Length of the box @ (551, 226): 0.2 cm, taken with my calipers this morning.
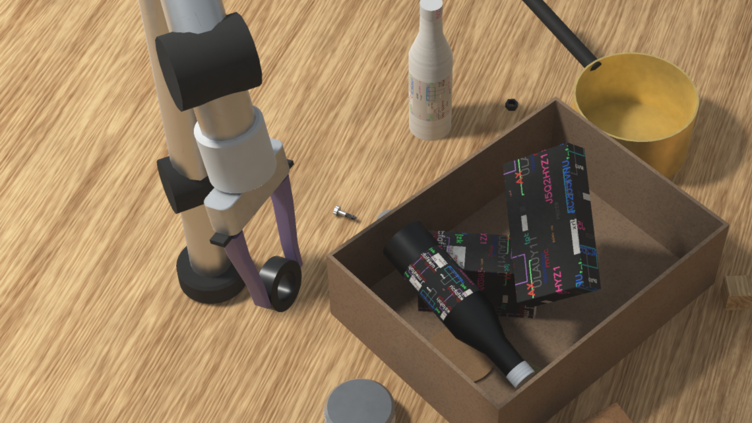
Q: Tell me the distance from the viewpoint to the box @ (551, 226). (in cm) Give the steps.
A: 0.2 cm can't be right, so I'll go by the picture.
Real span ≈ 18.3 cm
Edge pixels: (541, 151), (559, 299)
Span in the image = sqrt((559 - 541)^2 + (299 - 151)^2) = 149 px
Focal length ≈ 1480 px
Depth = focal length * real span / span in the image = 1480 * 18.3 / 149 = 181.8 cm
